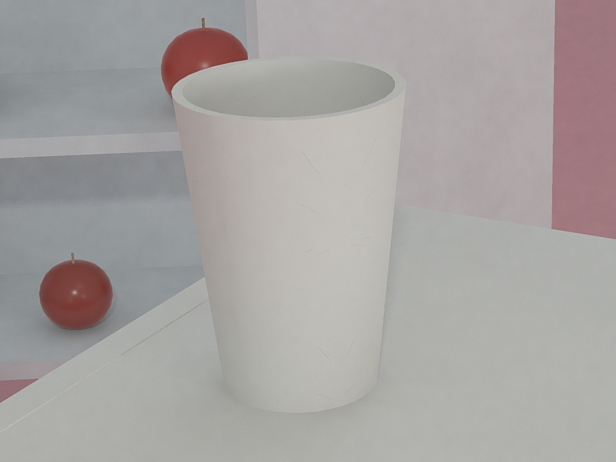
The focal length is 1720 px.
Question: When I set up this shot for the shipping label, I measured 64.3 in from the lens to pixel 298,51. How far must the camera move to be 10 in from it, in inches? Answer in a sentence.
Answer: It works out to 54.3 in.

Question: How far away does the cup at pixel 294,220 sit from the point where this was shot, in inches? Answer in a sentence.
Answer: It's 23.7 in away.

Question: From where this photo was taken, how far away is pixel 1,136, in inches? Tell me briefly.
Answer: Depth: 74.8 in.

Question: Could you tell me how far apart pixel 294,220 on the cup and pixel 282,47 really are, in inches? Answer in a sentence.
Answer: It comes to 40.7 in.

